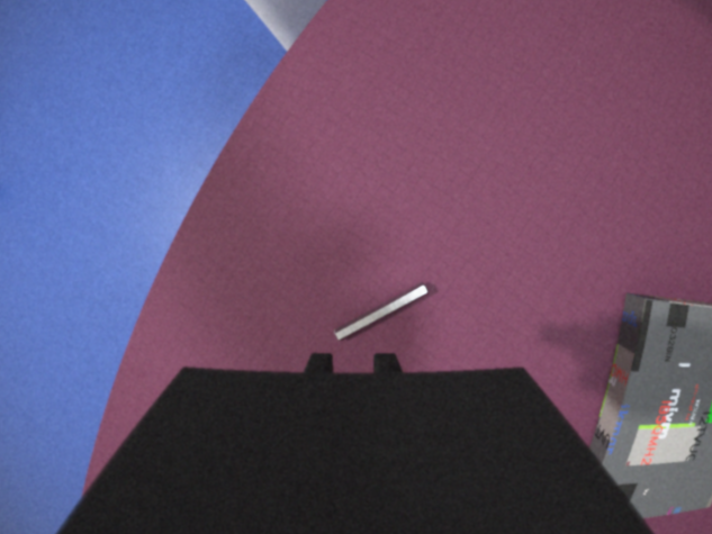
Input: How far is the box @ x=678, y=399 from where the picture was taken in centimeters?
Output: About 19.8cm
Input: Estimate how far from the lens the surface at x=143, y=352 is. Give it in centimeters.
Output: About 30.1cm
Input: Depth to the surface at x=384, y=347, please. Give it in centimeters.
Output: About 26.2cm
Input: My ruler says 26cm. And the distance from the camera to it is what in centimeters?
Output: 26cm
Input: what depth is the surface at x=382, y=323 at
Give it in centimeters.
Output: About 25.9cm
